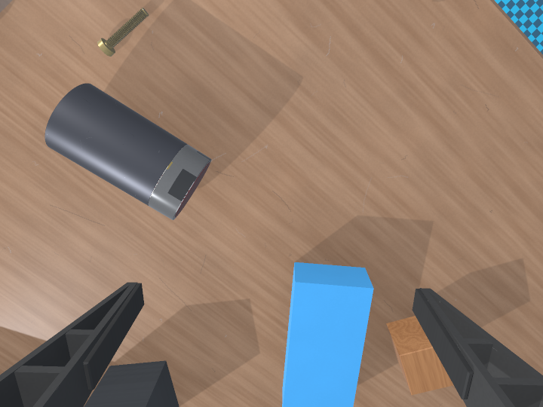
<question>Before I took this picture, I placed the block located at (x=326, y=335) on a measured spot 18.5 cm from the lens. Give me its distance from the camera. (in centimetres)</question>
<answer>18.5 cm</answer>
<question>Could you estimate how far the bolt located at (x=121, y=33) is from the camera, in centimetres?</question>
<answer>16.1 cm</answer>
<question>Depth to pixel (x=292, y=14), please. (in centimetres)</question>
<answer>16 cm</answer>
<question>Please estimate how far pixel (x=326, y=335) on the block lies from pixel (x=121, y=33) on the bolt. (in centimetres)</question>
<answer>17 cm</answer>
